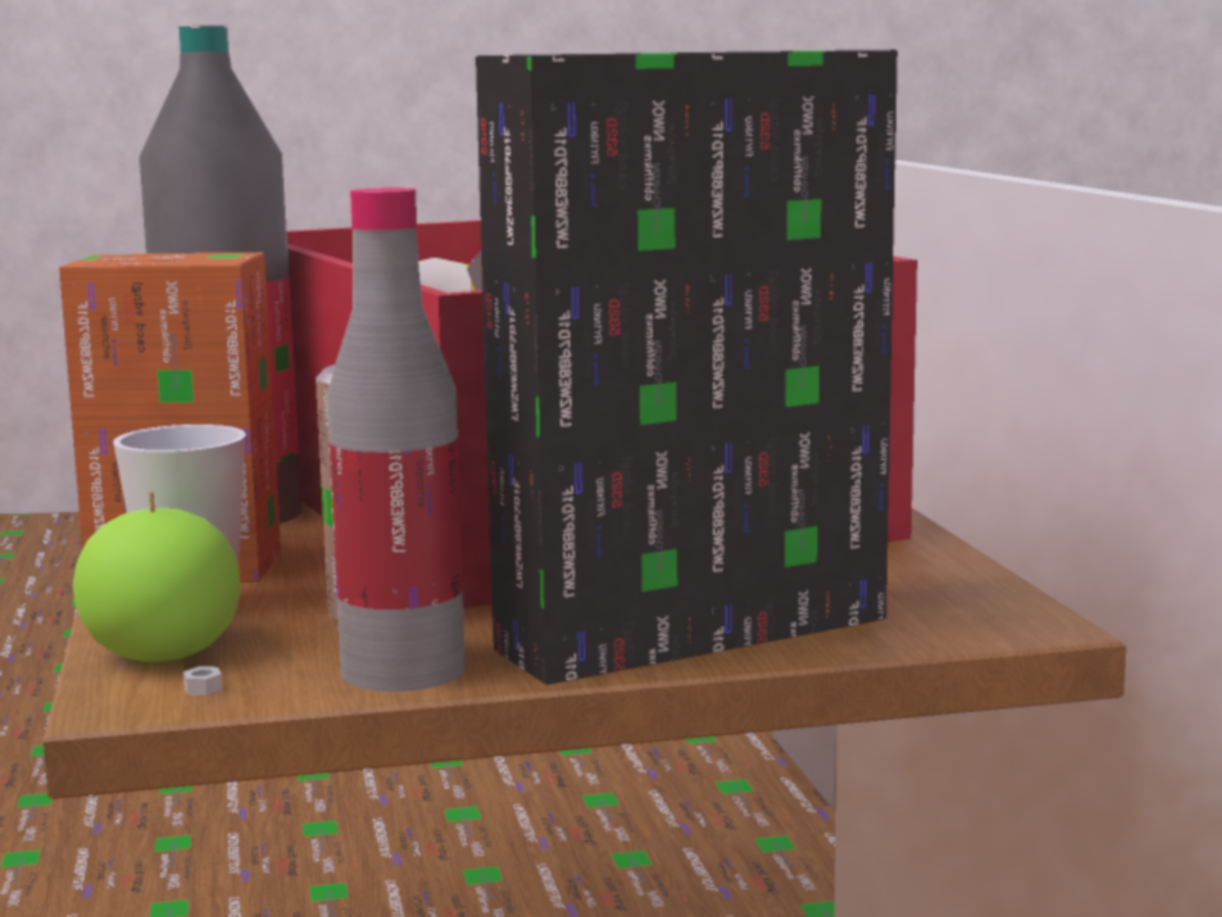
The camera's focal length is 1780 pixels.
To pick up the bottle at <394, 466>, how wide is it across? about 5.9 cm
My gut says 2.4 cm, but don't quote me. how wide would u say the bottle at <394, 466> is about 5.9 cm
